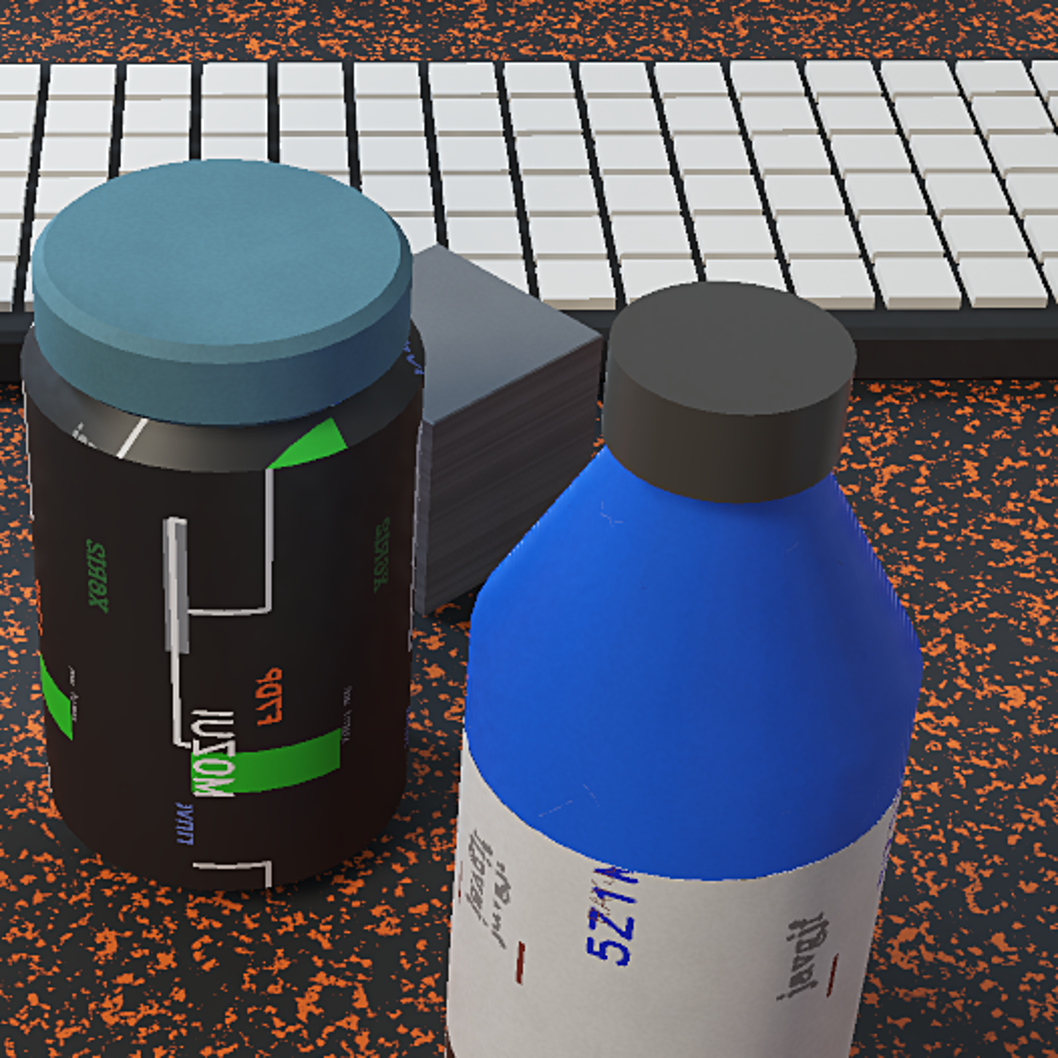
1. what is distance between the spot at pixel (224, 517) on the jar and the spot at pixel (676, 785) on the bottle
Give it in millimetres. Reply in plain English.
Going straight from the spot at pixel (224, 517) on the jar to the spot at pixel (676, 785) on the bottle covers 104 mm.
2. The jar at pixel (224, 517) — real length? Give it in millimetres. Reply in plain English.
The span of the jar at pixel (224, 517) along its longest direction is 124 mm.
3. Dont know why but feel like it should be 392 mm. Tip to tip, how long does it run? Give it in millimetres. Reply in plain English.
The span of the jar at pixel (224, 517) along its longest direction is 124 mm.
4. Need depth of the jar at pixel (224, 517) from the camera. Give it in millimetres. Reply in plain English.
The distance between the lens and the jar at pixel (224, 517) is 418 mm.
